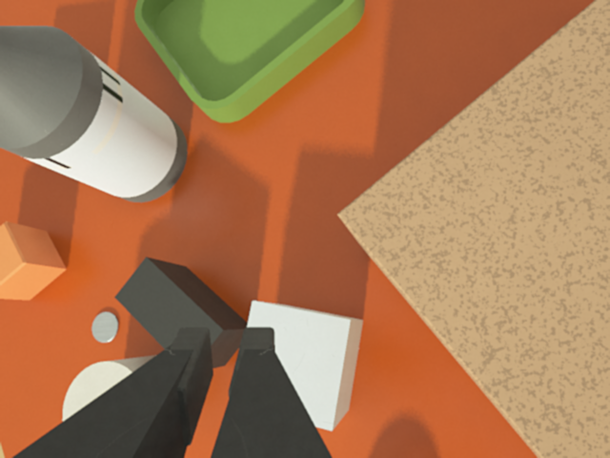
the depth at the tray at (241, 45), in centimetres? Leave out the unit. 32
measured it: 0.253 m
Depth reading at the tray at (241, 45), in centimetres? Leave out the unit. 25.3
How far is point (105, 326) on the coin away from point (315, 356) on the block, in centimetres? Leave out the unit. 13.3
